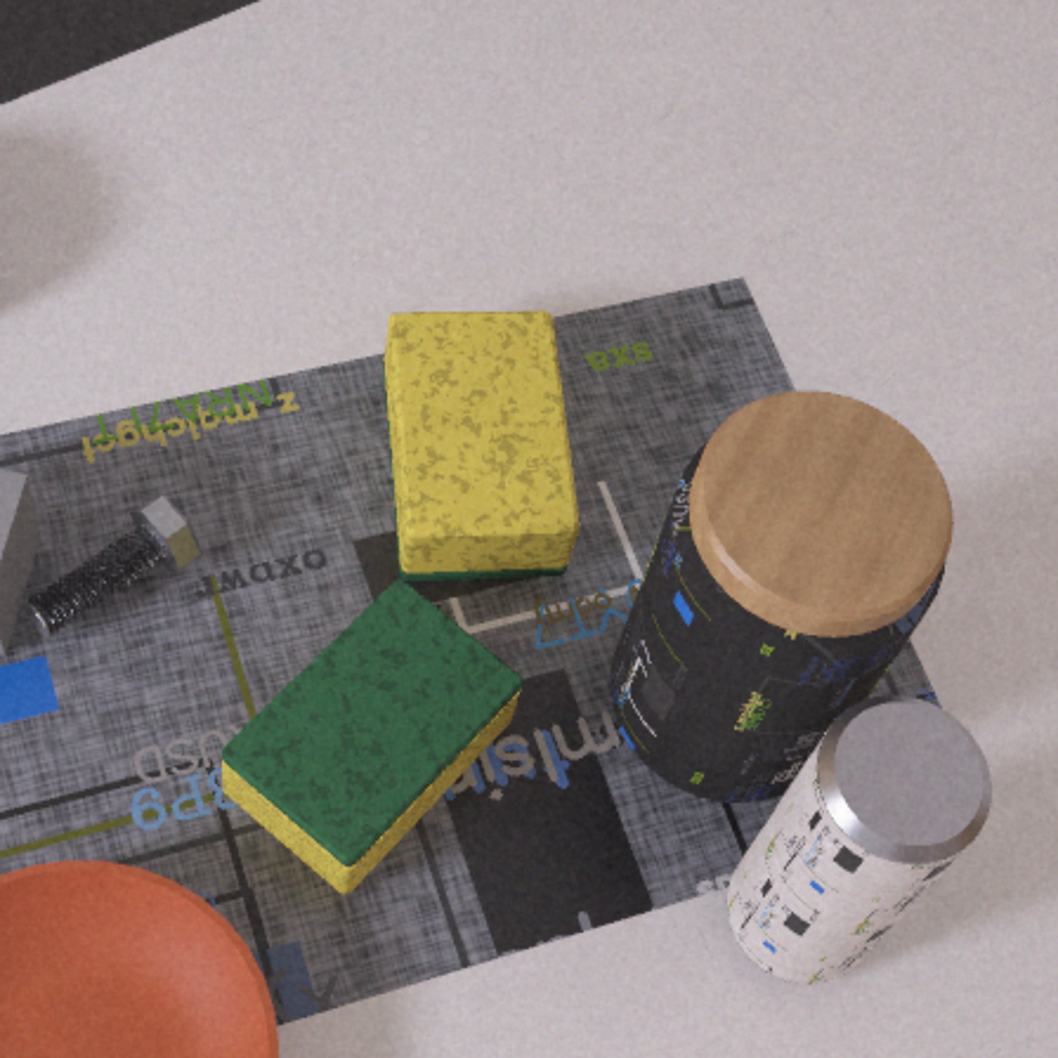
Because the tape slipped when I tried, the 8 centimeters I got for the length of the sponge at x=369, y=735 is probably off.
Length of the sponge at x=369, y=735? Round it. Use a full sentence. The overall length of the sponge at x=369, y=735 works out to 9 centimeters.
